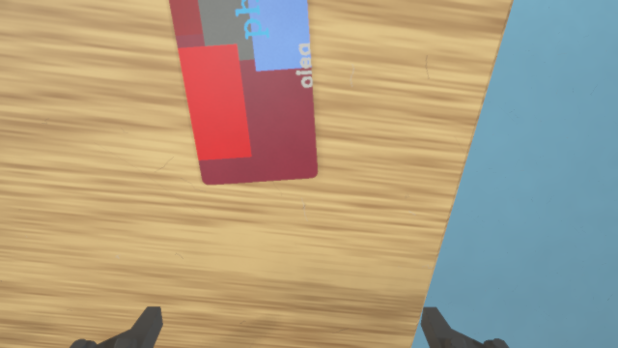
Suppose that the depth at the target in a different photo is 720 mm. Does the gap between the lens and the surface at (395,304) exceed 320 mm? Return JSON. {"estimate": false}
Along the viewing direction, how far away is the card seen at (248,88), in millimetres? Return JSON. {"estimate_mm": 175}
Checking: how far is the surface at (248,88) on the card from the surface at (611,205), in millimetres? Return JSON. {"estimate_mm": 1293}
